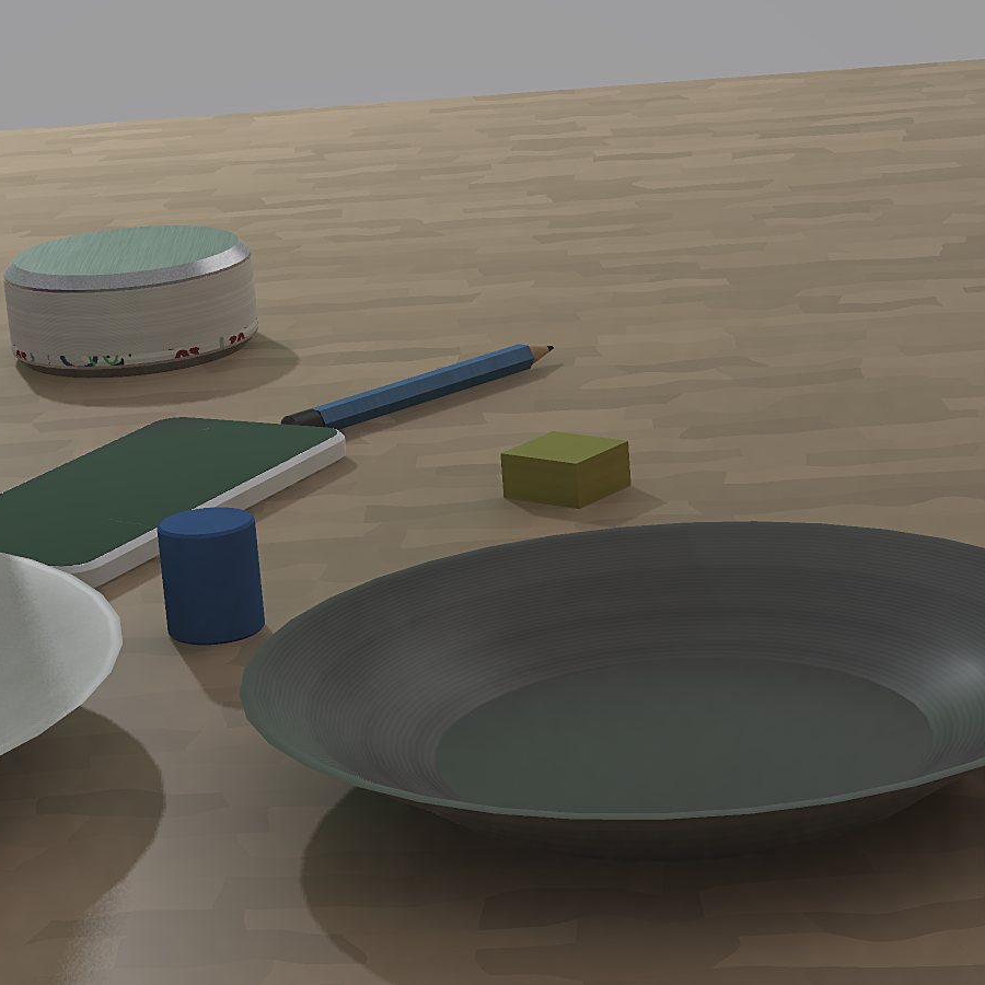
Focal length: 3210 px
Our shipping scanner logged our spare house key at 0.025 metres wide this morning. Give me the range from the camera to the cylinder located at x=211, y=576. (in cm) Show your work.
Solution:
True size ≈ 2.4 cm
Edges: (162, 581), (260, 571)
Apparent size = sqrt((260 - 162)^2 + (581 - 571)^2) = 99 px
Distance from the camera = focal length * true size / apparent size = 3210 * 2.4 / 99 = 77.8 cm
